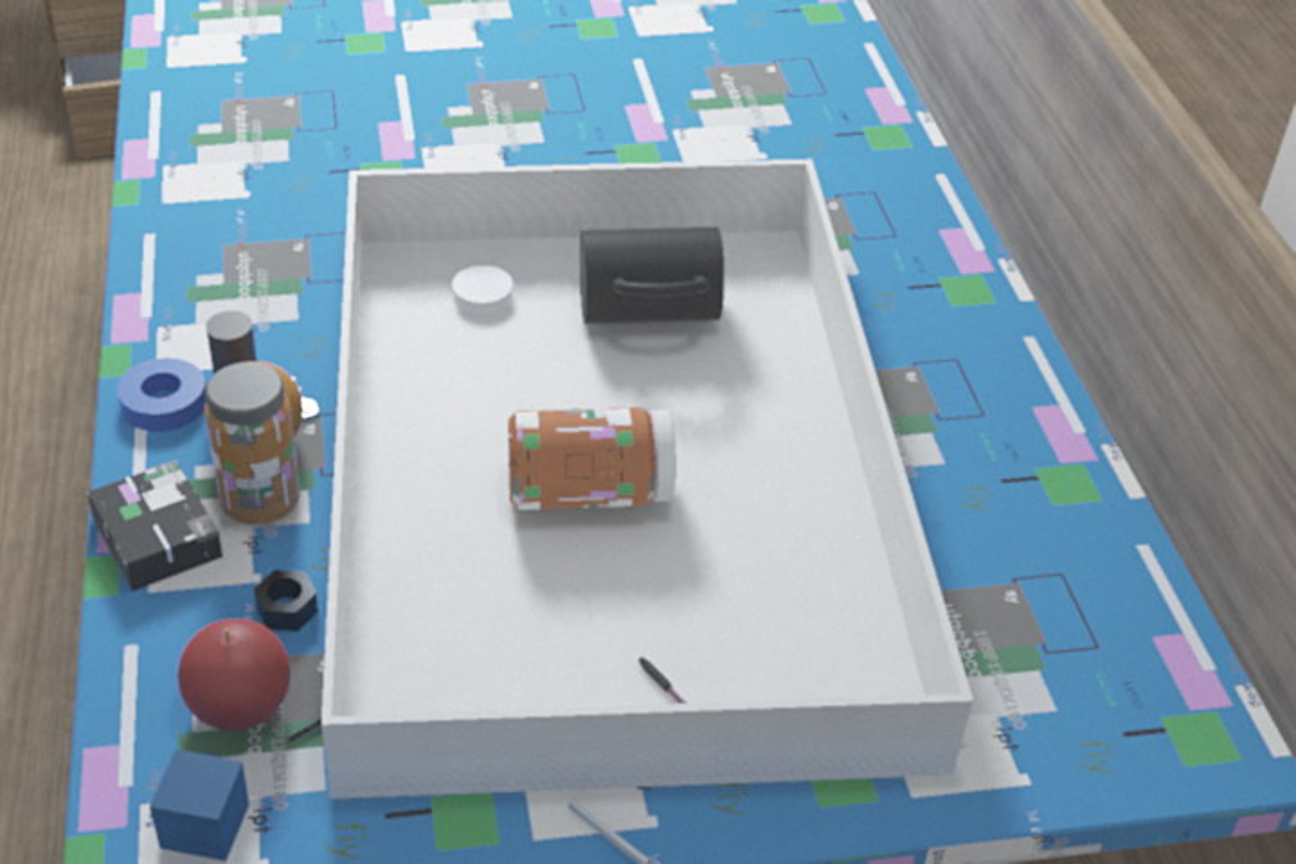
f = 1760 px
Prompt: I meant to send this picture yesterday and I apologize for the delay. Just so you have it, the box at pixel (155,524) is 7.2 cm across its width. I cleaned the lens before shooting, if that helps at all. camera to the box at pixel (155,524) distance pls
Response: About 125.5 cm

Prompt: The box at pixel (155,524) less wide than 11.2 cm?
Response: Yep

